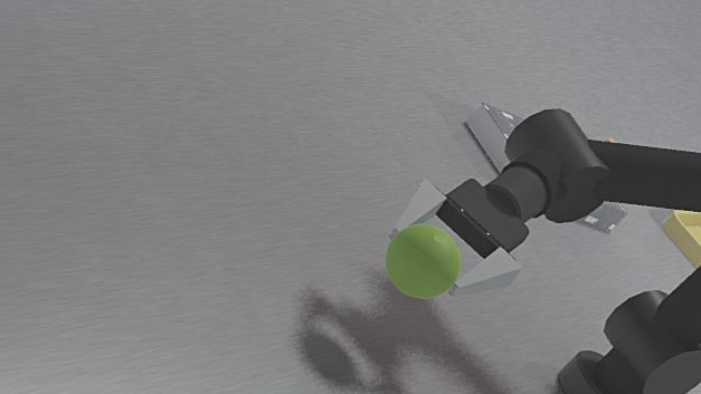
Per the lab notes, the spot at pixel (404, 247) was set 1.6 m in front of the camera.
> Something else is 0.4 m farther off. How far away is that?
2 m
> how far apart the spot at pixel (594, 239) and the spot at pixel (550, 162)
approximately 0.43 m
